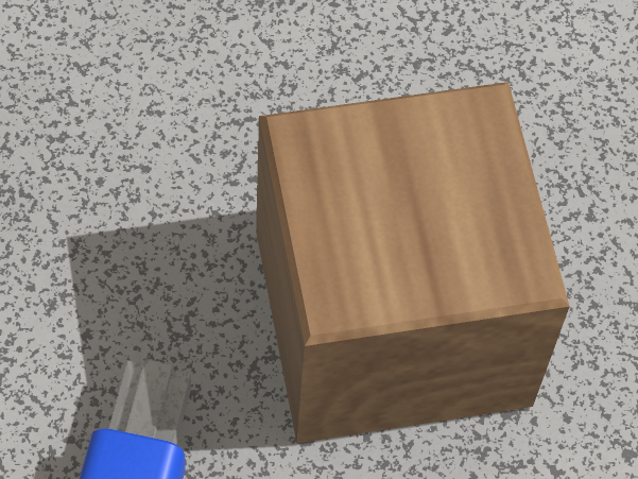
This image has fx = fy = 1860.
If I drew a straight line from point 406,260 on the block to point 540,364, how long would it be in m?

Somewhere around 0.036 m.

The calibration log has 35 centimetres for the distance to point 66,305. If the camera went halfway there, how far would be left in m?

That comes to 0.175 m.

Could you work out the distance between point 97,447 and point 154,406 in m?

I get 0.013 m.

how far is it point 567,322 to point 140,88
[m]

It comes to 0.097 m.

